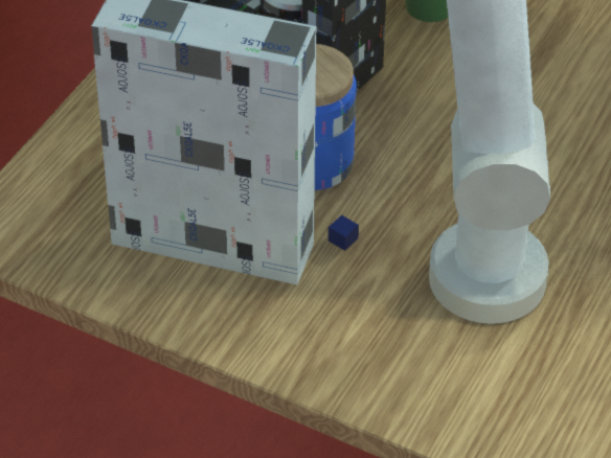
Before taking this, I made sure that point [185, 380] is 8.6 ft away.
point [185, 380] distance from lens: 8.6 ft
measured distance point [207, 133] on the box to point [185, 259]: 0.5 ft
